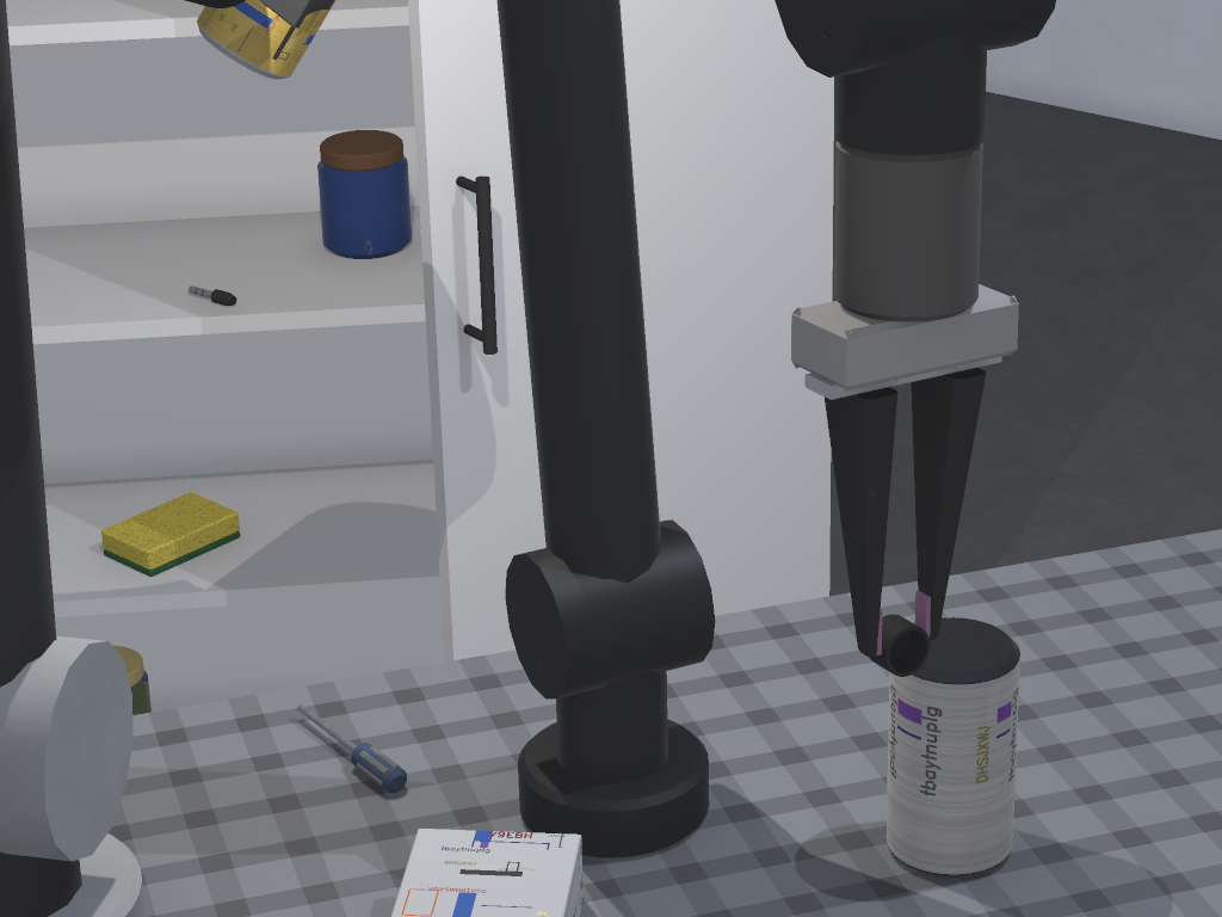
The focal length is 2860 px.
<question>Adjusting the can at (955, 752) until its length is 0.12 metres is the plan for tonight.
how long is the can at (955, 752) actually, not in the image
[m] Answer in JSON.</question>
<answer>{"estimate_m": 0.13}</answer>
